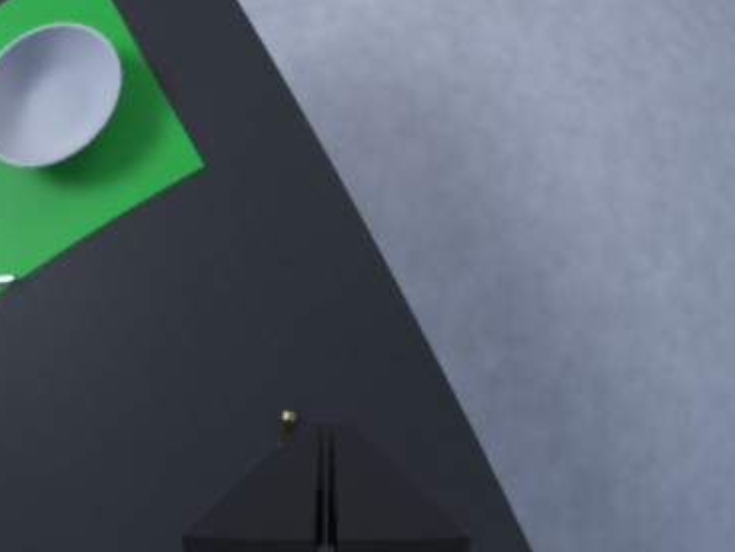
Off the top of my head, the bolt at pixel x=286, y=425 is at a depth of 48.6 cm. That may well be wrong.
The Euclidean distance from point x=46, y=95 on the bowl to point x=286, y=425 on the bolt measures 28.4 cm.
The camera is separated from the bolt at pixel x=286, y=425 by 35.9 cm.
